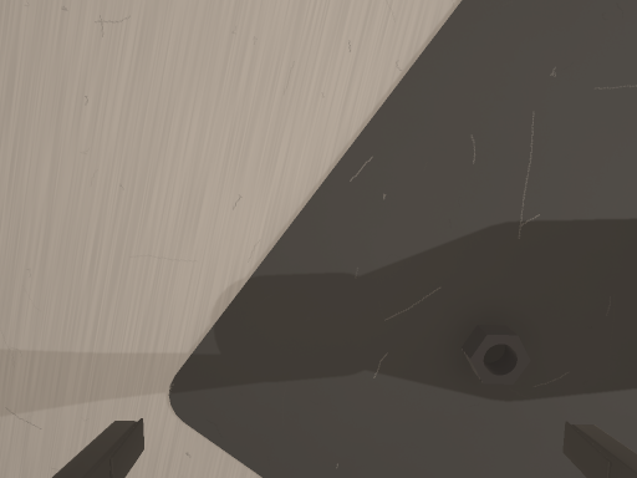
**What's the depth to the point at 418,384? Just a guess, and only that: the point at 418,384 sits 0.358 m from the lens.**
Around 0.159 m.

